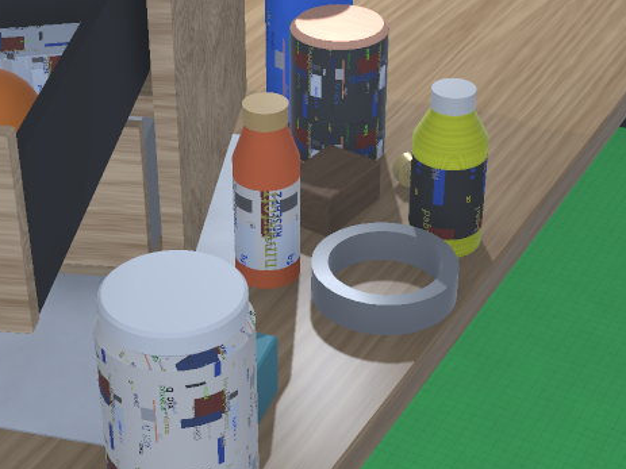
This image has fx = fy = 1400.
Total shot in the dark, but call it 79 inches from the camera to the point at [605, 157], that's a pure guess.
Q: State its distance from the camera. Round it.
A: about 94 inches
